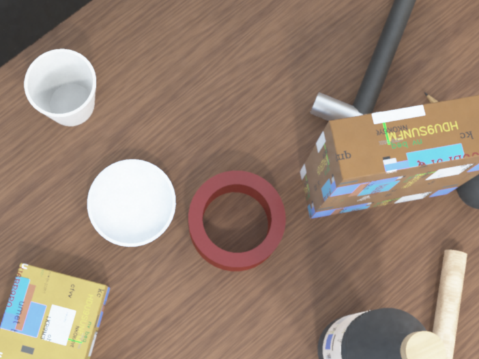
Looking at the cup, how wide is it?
3.2 inches
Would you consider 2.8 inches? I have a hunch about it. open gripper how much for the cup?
Close to 3.2 inches.
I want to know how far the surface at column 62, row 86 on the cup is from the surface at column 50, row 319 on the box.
Straight line: 10.9 inches.
